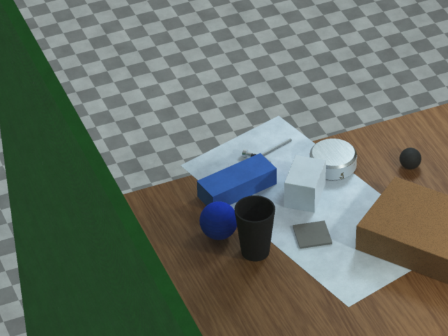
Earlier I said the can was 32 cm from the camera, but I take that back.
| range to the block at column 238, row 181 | 318 cm. |
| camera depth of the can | 322 cm. |
